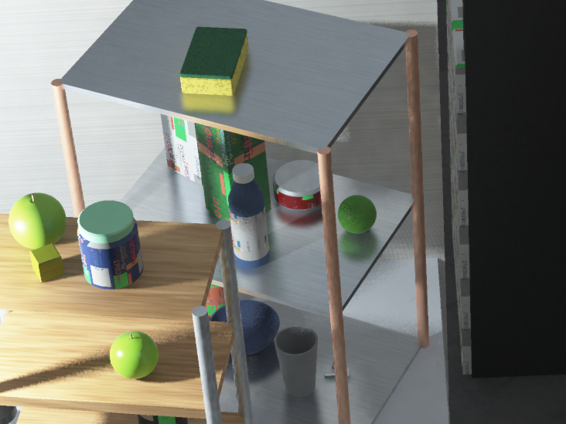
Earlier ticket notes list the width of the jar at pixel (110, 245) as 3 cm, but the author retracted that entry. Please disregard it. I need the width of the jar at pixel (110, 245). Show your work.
Depth: about 269.9 cm
Opposite edges: (80, 249), (138, 240)
Size in pixels = sqrt((138 - 80)^2 + (249 - 240)^2) = 59 px
Focal length: about 2140 px
True size = depth * size in pixels / focal length = 269.9 * 59 / 2140 = 7.4 cm
